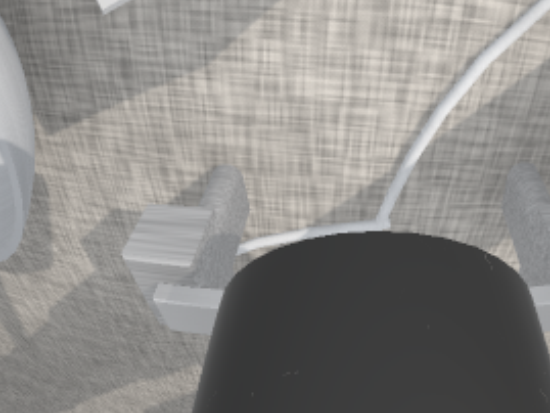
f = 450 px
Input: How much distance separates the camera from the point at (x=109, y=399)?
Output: Roughly 34.1 cm.
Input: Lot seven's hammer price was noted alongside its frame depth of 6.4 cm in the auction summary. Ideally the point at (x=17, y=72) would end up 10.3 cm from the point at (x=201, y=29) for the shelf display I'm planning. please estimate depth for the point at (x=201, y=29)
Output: Roughly 11.6 cm.
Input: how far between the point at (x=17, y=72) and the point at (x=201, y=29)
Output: Roughly 5.6 cm.
